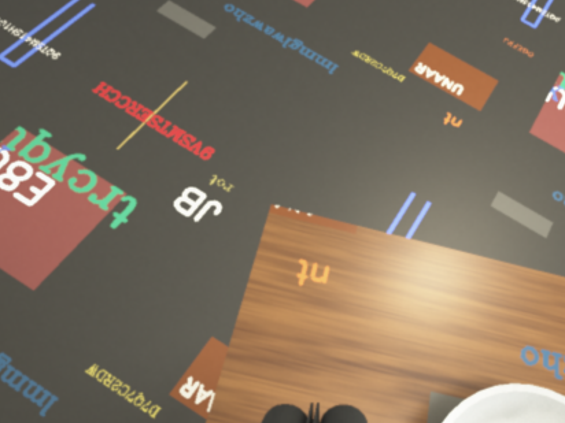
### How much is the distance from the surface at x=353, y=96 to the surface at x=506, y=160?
About 9.9 centimetres

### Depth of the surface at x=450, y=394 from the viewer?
About 21.8 centimetres

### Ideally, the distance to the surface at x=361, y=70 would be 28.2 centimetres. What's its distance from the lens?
About 30.7 centimetres

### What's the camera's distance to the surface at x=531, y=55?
About 32.2 centimetres

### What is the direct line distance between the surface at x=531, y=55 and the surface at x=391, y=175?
About 14.5 centimetres

